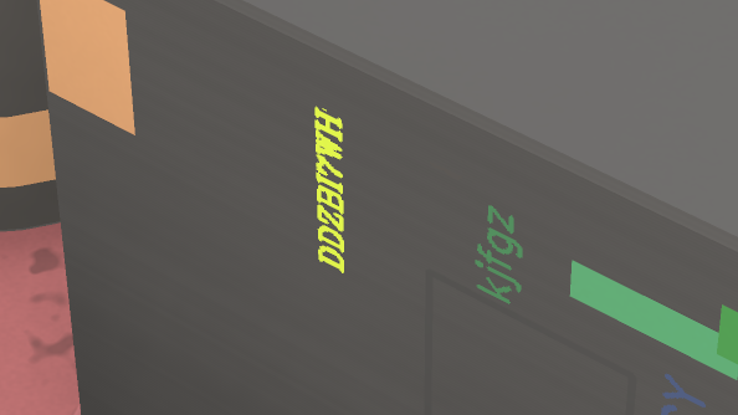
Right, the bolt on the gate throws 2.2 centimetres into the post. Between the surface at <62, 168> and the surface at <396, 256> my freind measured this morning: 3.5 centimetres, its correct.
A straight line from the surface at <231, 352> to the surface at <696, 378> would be 4.8 centimetres long.
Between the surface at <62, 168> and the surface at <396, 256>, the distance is 3.5 centimetres.
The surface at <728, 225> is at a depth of 19.2 centimetres.
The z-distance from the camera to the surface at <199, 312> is 23.5 centimetres.
